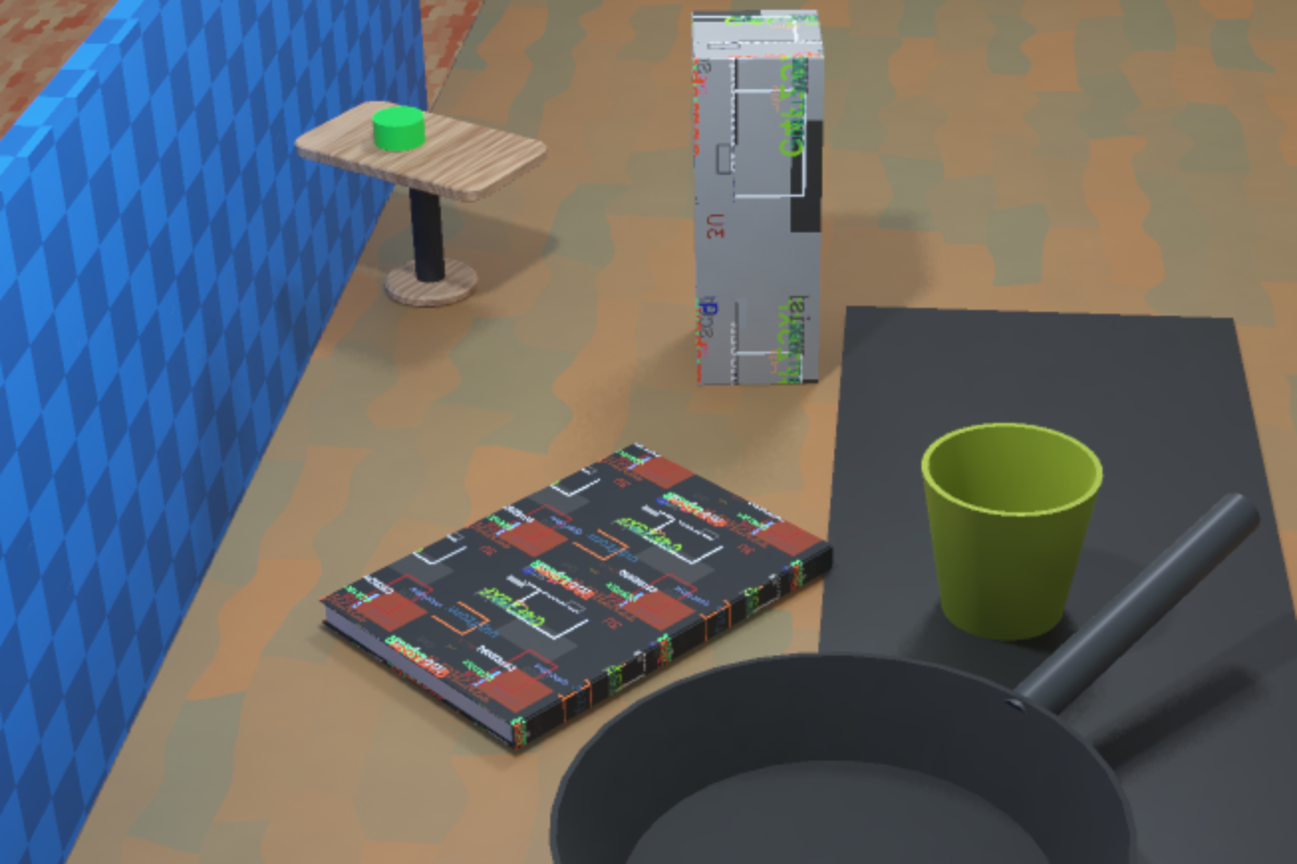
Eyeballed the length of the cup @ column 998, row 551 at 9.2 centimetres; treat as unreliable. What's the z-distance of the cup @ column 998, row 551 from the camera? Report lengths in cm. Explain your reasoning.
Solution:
True span ≈ 10.7 cm
Edge pixels: (1011, 424), (1011, 638)
Span in pixels = 638 − 424 = 214 px
Focal length ≈ 2410 px
Depth = focal length × true span ÷ span in pixels = 2410 × 10.7 ÷ 214 = 120.5 cm
